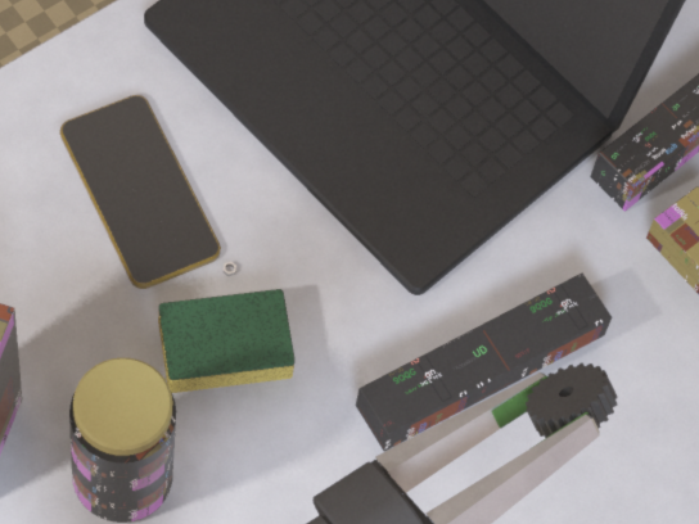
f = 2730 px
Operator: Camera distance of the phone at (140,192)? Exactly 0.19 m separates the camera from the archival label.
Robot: 2.12 m
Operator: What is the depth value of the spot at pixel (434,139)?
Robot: 2.15 m
